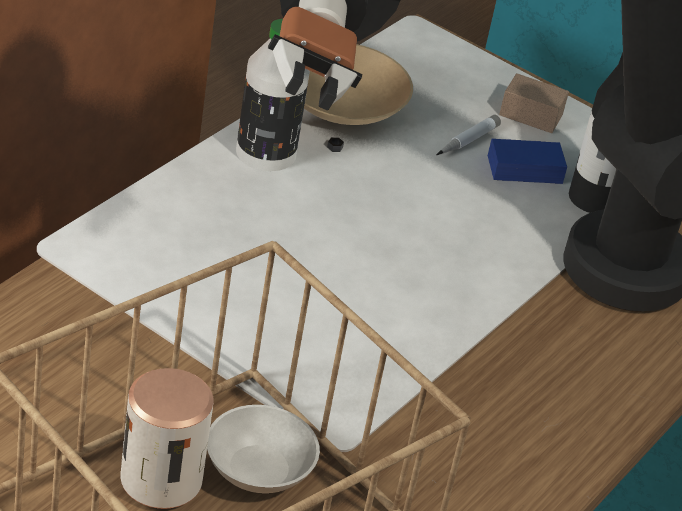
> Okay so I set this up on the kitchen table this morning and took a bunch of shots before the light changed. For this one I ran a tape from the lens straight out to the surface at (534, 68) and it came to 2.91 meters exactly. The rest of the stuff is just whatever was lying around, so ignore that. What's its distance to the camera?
2.91 meters.
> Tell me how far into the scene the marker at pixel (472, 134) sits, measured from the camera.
About 2.42 meters.
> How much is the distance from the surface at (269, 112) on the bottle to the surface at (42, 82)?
About 0.49 meters.
